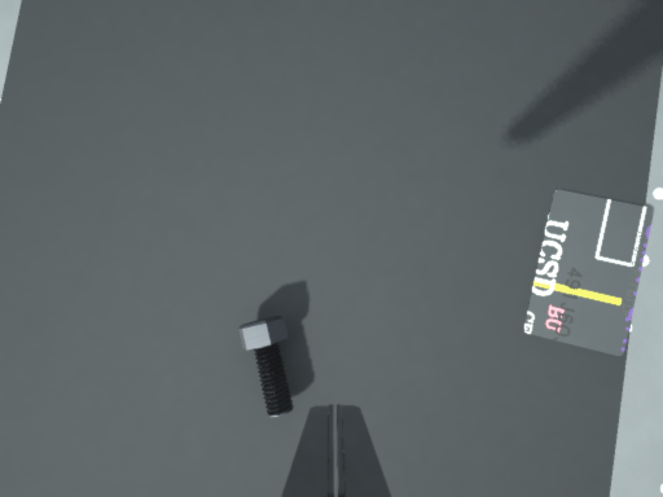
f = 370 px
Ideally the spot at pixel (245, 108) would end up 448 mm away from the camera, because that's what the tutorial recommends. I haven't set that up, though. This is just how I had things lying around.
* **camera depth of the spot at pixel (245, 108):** 243 mm.
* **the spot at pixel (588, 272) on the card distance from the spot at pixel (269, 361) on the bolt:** 190 mm.
